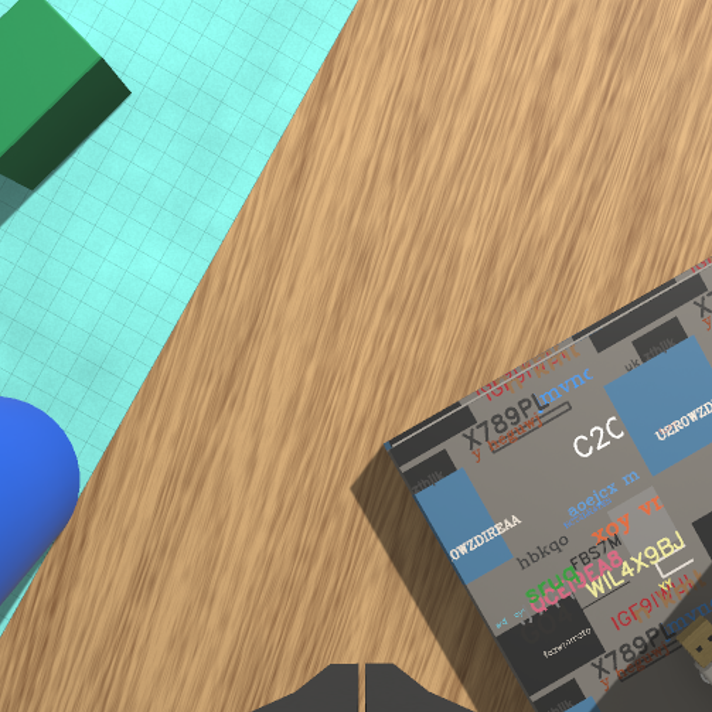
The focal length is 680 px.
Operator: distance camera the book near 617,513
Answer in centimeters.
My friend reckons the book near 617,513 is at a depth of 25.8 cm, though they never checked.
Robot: About 23.3 cm
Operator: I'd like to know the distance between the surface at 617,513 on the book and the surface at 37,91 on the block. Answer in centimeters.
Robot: About 23.3 cm
